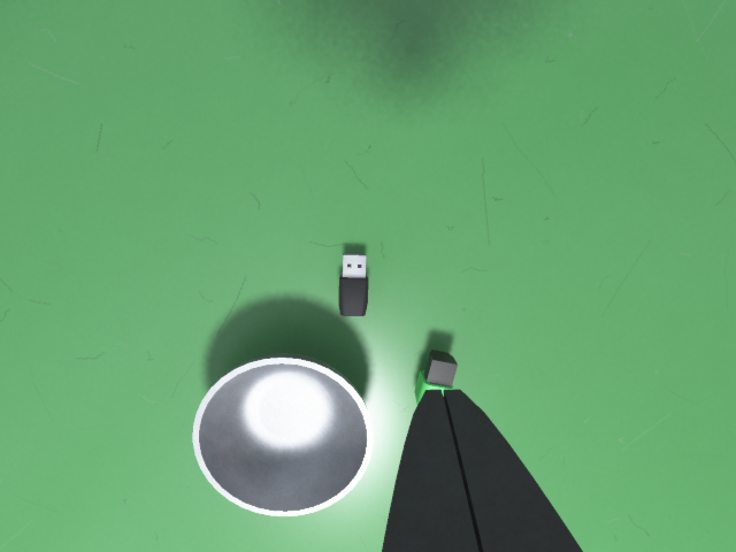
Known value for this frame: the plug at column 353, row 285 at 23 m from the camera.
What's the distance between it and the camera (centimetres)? 23 m can't be right. It looks like about 23 centimeters.
